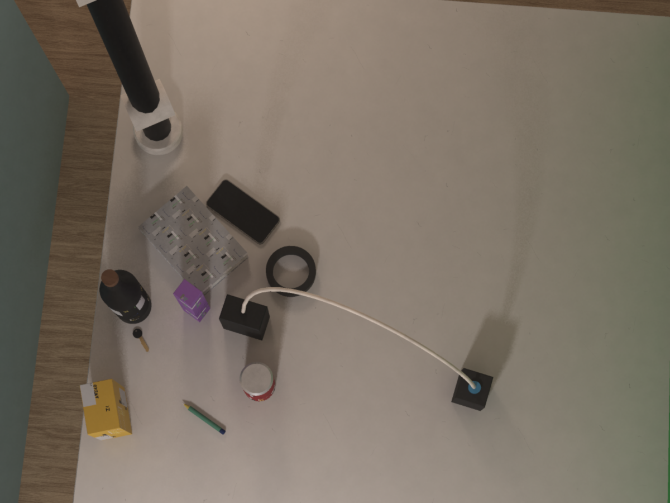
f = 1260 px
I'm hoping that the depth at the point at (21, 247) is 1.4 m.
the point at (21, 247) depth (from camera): 3.2 m
